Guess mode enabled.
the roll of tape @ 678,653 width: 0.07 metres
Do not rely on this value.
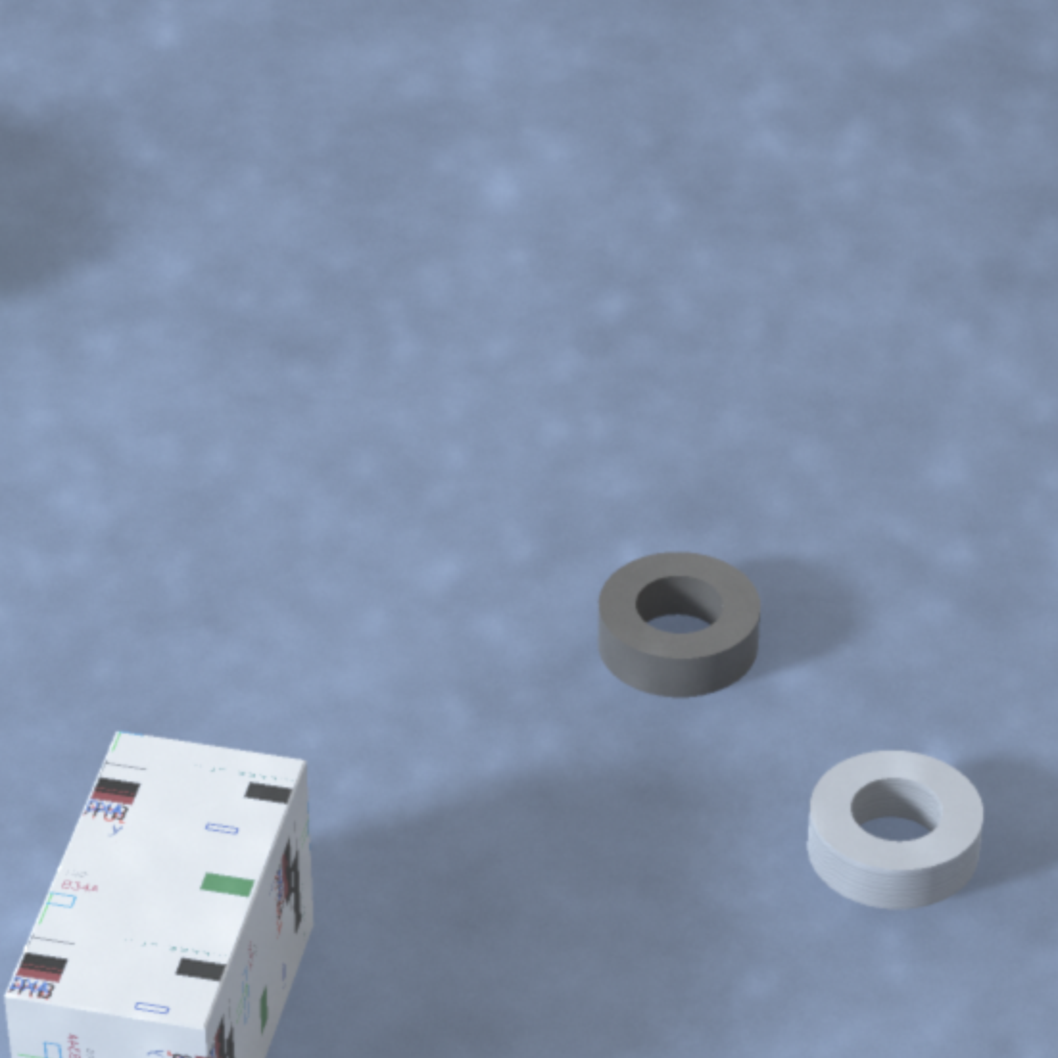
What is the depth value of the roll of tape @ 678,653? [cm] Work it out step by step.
Actual size ~ 5.8 cm
Opposite edges: (598, 624), (759, 624)
Size in pixels = 759 - 598 = 161 px
Focal length ~ 4380 px
Distance from the camera = focal length * actual size / size in pixels = 4380 * 5.8 / 161 = 157.8 cm
